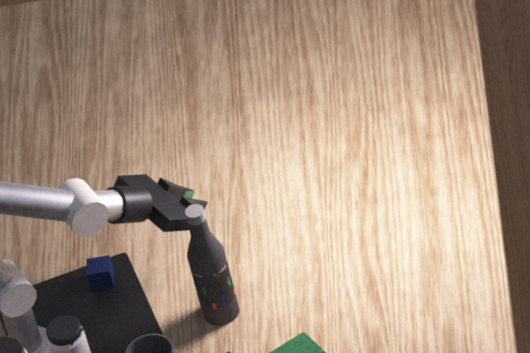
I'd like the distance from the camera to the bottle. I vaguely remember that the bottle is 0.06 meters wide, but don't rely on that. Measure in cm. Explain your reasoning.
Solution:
Actual span ≈ 5.9 cm
Opposite edges: (190, 269), (226, 260)
Span in the image = √((226 − 190)² + (269 − 260)²) = 37 px
Focal length ≈ 2920 px
Depth = focal length × actual span ÷ span in the image = 2920 × 5.9 ÷ 37 = 465.6 cm
